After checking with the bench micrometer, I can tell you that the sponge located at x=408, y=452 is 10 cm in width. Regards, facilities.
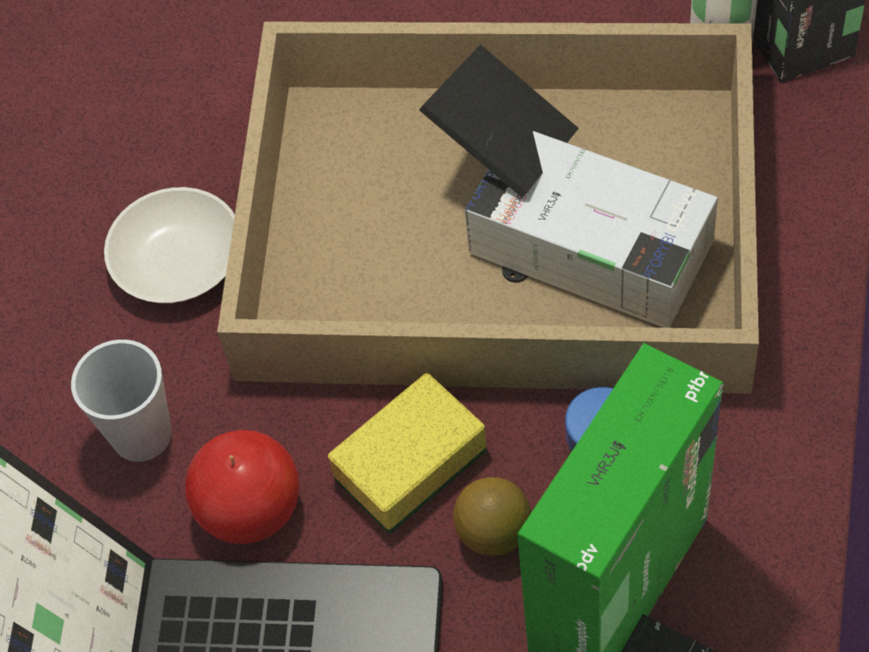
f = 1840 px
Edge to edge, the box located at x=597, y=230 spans 15 cm.
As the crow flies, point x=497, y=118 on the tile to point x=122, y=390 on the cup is 49 cm.
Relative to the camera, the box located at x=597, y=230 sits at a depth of 190 cm.
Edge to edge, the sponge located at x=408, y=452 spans 10 cm.
